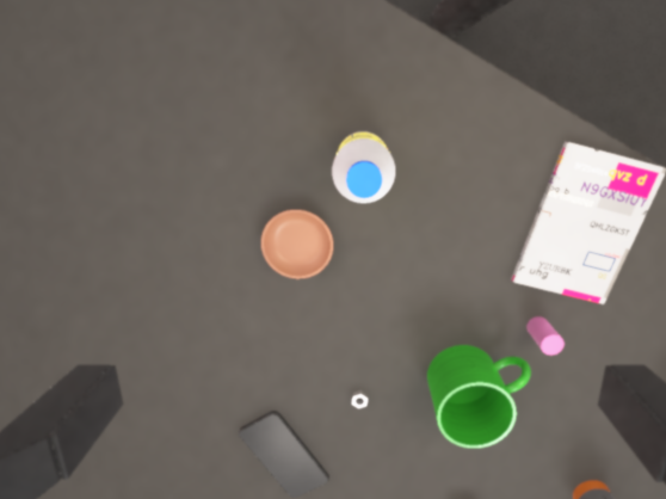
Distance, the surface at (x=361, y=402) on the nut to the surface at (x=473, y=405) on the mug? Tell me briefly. approx 5.9 inches
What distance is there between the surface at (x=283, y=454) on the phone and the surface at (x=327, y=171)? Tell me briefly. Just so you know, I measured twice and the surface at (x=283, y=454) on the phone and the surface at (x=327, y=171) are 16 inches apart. No need to estimate: it's 16 inches.
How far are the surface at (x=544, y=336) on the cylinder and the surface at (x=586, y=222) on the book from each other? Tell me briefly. It comes to 5.6 inches.
